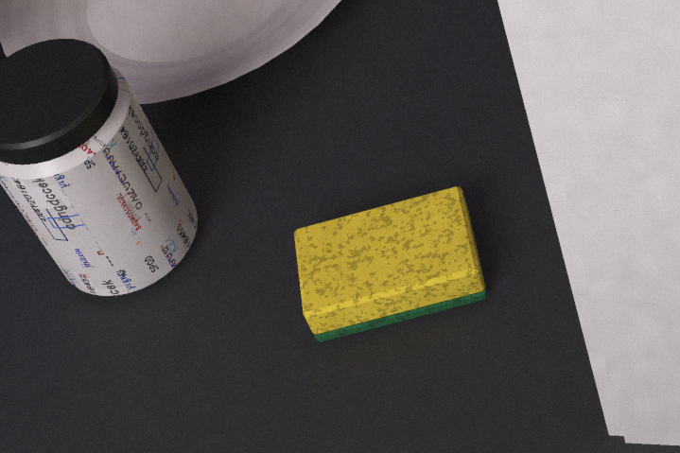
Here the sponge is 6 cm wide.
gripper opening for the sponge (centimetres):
6
